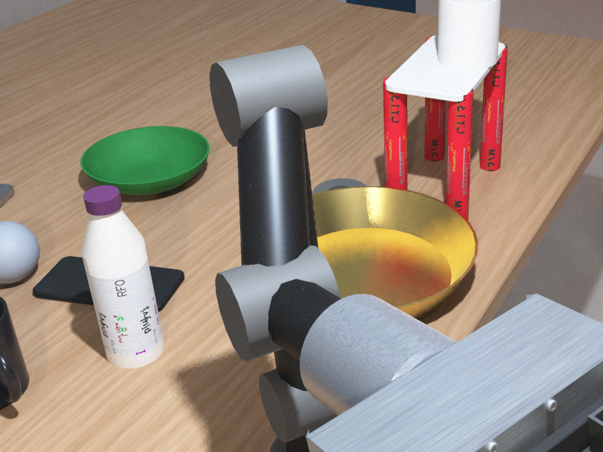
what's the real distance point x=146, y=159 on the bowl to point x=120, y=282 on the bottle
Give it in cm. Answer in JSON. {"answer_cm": 42.9}
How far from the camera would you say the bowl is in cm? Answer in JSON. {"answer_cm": 116.2}
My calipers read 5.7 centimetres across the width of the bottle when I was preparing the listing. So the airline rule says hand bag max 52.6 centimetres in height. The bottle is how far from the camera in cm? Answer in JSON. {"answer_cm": 81.8}
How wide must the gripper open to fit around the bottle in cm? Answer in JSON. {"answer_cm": 5.7}
